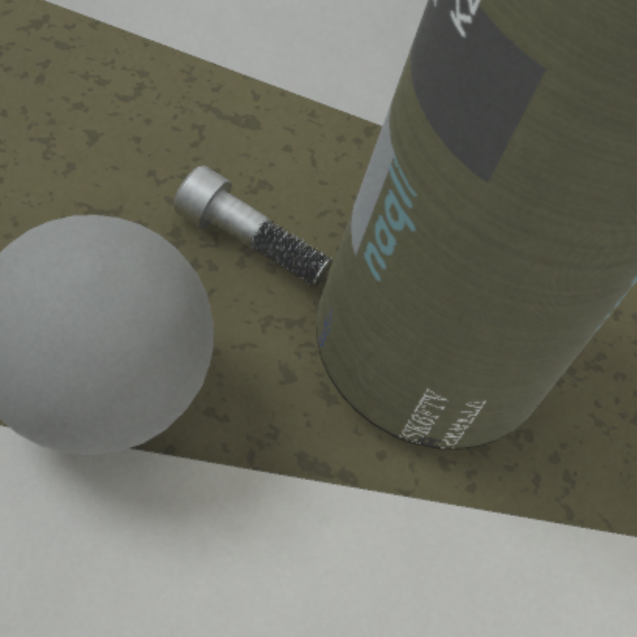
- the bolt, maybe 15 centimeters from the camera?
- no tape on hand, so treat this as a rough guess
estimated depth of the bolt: 22.5 centimeters
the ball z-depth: 16.5 centimeters
